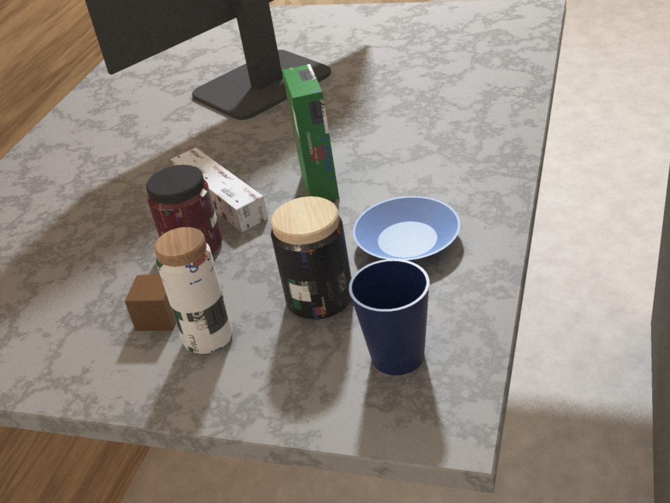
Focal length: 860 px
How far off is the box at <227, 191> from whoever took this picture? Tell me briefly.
Roughly 1230 millimetres from the viewpoint.

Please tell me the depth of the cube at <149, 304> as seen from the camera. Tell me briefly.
About 1044 millimetres from the camera.

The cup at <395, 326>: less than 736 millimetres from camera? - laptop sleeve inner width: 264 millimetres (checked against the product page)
no

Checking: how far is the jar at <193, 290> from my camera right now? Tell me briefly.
Close to 960 millimetres.

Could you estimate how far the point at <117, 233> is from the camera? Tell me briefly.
It's 1254 millimetres away.

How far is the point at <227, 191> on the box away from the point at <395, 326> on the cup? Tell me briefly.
429 millimetres

